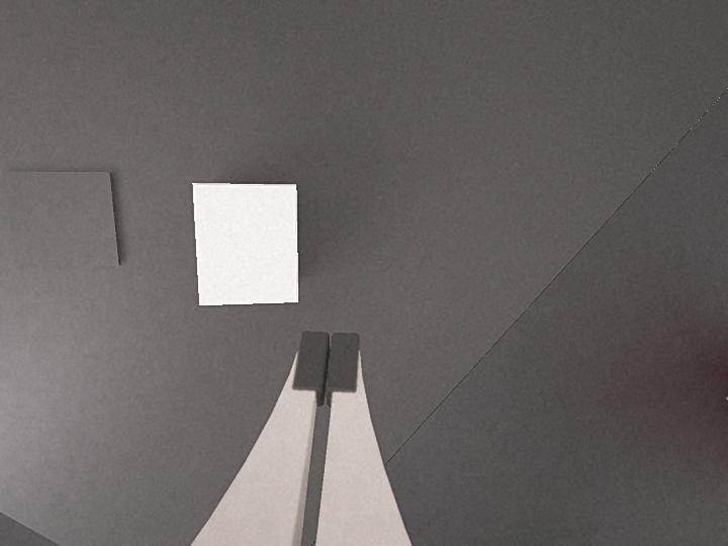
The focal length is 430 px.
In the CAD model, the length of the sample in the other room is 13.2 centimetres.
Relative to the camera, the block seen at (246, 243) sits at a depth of 25.7 centimetres.
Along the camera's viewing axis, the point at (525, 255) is 36.4 centimetres out.
